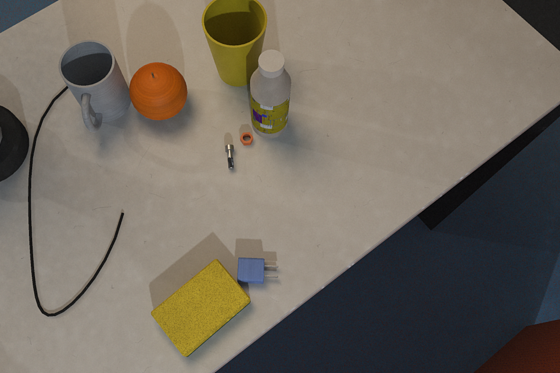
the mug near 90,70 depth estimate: 74.4 cm
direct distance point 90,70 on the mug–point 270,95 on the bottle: 27.8 cm
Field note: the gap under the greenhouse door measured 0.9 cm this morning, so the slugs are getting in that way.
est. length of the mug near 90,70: 11.3 cm
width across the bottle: 4.8 cm
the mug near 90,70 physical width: 6.8 cm
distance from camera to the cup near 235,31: 74.6 cm
